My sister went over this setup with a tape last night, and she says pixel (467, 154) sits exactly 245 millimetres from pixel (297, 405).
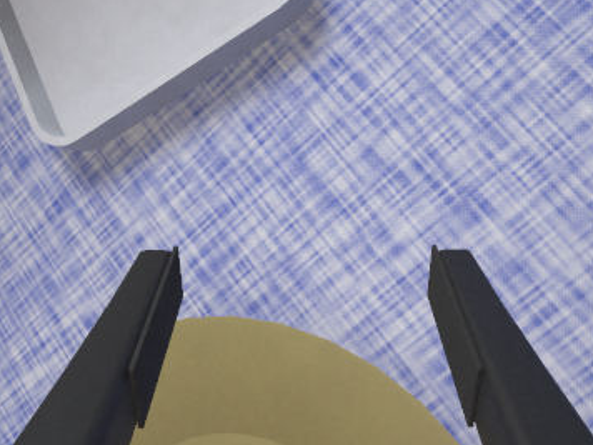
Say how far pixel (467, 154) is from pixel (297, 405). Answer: 245 millimetres
